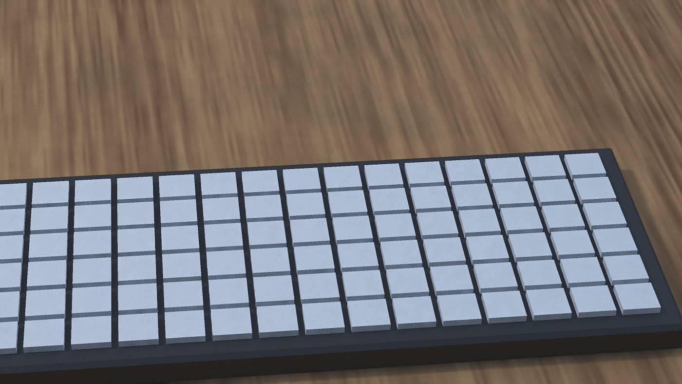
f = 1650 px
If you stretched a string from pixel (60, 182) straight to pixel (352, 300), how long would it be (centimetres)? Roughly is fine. Around 16 centimetres
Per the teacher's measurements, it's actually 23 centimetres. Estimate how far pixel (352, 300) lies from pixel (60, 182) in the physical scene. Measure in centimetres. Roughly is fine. 23 centimetres
